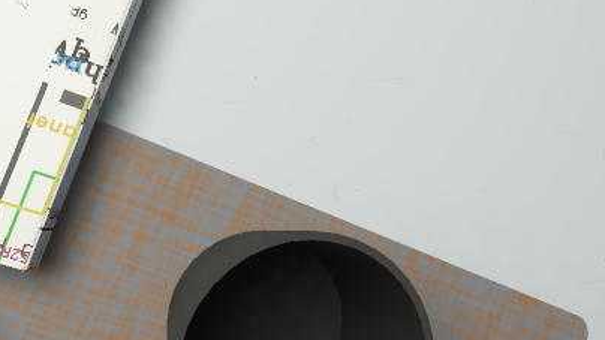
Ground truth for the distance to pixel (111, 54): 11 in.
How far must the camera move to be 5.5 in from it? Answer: 5.5 in
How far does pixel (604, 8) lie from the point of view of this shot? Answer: 14.6 in
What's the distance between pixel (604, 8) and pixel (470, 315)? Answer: 8.3 in
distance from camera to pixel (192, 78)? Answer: 12.3 in
